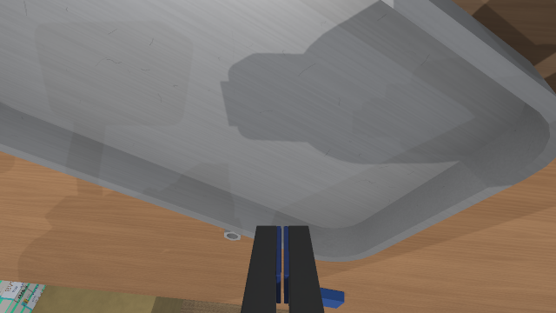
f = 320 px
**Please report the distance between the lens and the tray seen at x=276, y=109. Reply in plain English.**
Looks like 0.156 meters.

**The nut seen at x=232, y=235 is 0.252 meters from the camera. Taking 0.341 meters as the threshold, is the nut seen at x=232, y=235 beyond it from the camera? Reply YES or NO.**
NO

